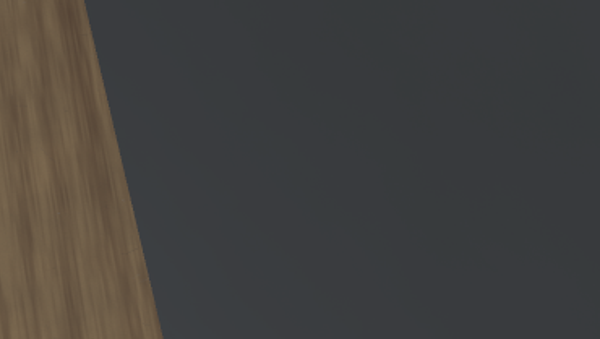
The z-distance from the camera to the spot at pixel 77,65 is 951 millimetres.
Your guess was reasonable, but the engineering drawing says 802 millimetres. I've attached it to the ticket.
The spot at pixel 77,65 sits 802 millimetres from the camera.
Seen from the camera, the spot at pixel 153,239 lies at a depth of 550 millimetres.
